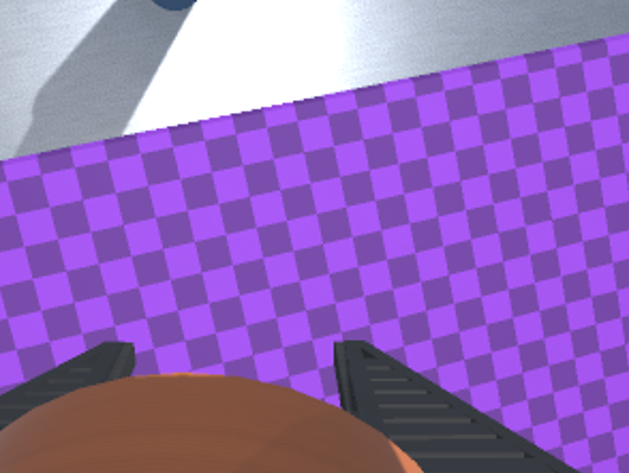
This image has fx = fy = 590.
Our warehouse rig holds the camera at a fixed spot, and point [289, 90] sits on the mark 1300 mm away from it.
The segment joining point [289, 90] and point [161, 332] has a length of 1085 mm.
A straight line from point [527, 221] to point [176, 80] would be 1063 mm long.
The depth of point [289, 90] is 1300 mm.
